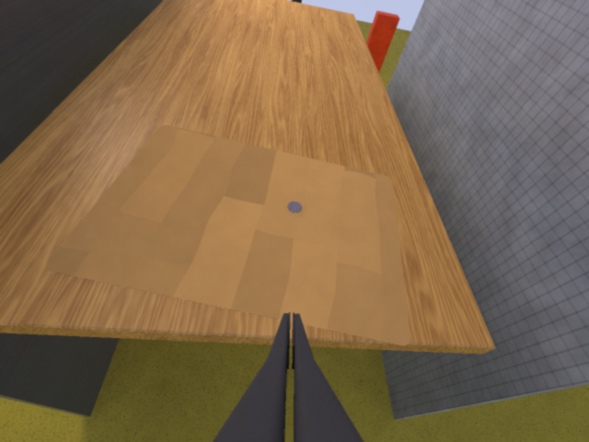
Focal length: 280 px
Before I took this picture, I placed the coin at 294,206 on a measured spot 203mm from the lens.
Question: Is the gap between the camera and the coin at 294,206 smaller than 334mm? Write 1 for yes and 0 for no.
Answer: 1

